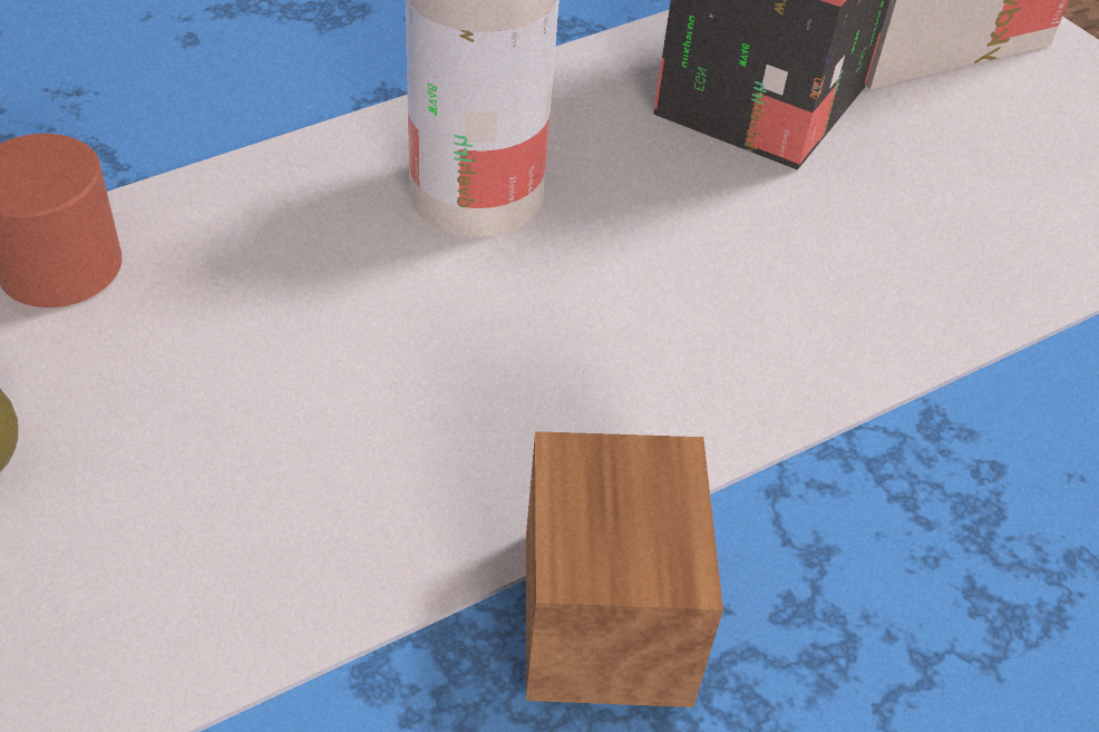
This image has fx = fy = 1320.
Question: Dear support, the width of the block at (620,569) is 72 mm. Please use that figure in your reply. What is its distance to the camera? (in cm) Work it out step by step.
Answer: Real size ~ 7.2 cm (given)
Endpoints: (526, 566), (718, 572)
Size in pixels = sqrt((718 - 526)**2 + (572 - 566)**2) = 192 px
Distance from the camera = focal length * real size / size in pixels = 1320 * 7.2 / 192 = 49.5 cm
